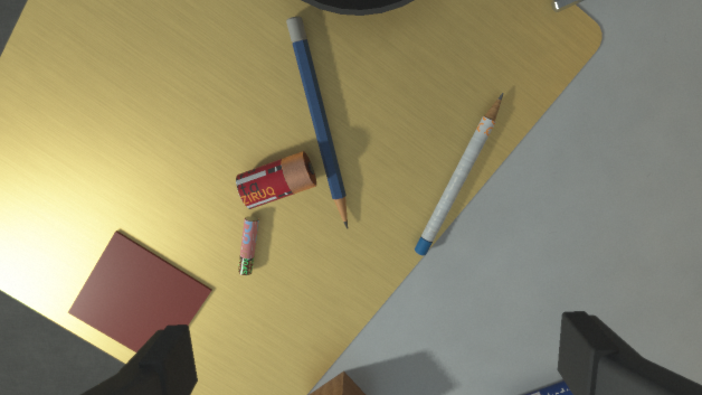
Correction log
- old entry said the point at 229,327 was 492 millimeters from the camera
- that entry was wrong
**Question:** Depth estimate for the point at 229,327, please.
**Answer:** Close to 372 millimeters.

